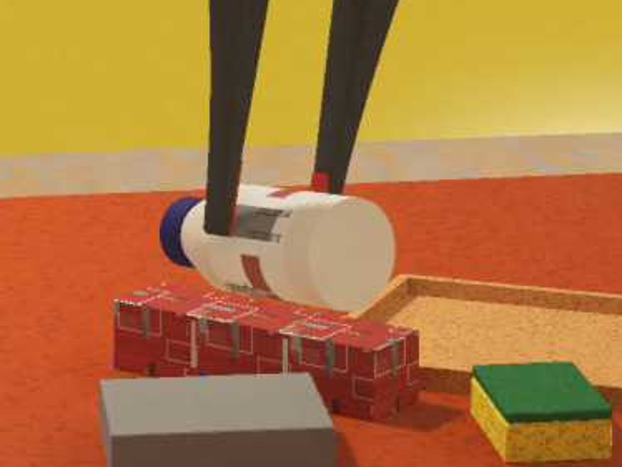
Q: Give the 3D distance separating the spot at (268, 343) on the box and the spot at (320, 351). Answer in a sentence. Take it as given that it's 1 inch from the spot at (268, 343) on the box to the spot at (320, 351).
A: The direct distance between the spot at (268, 343) on the box and the spot at (320, 351) works out to 1 inch.
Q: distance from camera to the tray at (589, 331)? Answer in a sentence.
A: Relative to the camera, the tray at (589, 331) sits at a depth of 47.9 inches.
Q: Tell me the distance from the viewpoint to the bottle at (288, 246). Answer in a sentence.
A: Relative to the camera, the bottle at (288, 246) sits at a depth of 30.3 inches.
